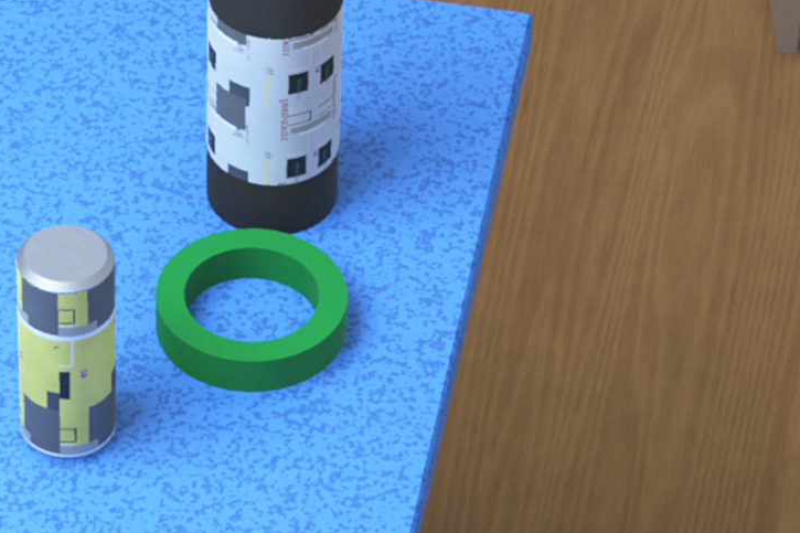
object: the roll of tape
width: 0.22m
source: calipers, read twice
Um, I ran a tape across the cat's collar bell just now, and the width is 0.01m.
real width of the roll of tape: 0.22m
